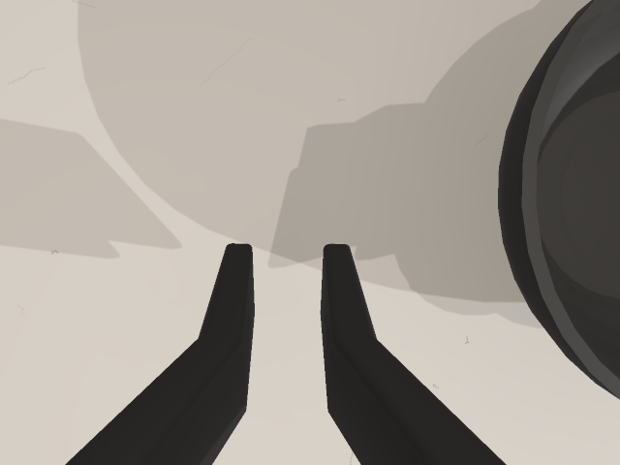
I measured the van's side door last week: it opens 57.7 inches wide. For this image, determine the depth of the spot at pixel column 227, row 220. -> Around 5.4 inches.
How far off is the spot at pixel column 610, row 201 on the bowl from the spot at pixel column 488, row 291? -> Around 1.6 inches.
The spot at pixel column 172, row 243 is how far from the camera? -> Around 5.3 inches.
